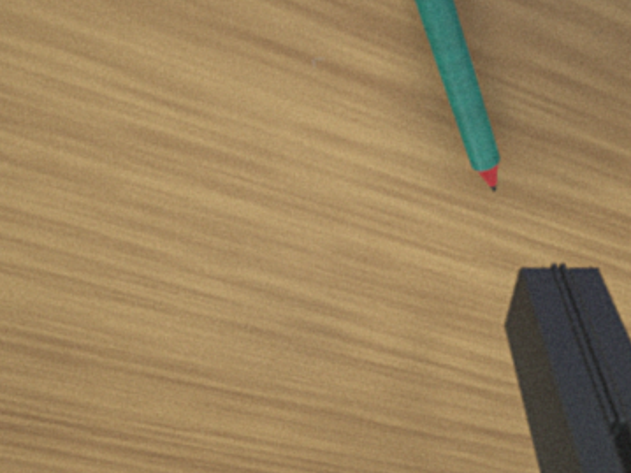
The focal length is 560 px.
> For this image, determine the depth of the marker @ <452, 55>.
That's 6.7 inches.
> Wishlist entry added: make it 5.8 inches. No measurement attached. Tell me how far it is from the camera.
The marker @ <452, 55> sits about 6.7 inches away.
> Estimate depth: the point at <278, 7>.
7 inches, roughly.
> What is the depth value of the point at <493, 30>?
Roughly 6.9 inches.
